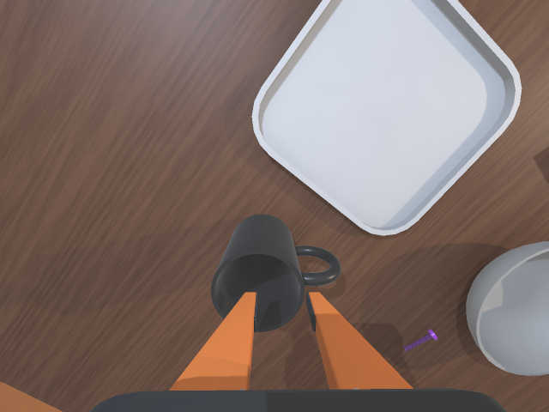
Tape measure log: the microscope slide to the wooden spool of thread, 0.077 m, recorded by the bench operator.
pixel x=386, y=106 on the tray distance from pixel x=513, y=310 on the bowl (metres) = 0.285
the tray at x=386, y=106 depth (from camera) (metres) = 0.213
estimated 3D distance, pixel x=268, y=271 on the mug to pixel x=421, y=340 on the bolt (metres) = 0.206
